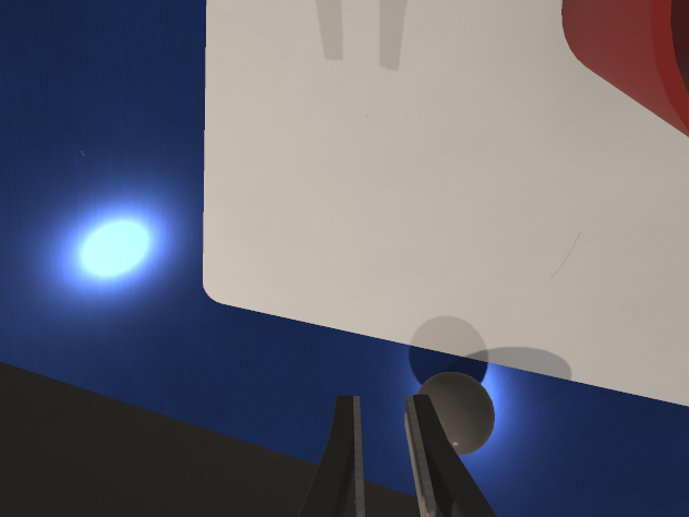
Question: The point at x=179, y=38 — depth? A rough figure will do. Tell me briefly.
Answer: Maybe 20 centimeters.

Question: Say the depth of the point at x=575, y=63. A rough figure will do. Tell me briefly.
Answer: 18 centimeters, roughly.

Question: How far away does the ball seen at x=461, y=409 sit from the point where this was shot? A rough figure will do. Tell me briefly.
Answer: It's roughly 21 centimeters from the lens.

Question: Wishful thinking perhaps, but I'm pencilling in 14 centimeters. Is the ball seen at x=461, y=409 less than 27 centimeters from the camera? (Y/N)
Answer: Y

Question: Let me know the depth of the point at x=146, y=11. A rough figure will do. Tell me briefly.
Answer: 19 centimeters from the camera.

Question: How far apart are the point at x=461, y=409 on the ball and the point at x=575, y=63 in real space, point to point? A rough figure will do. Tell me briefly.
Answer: They're about 15 centimeters apart.

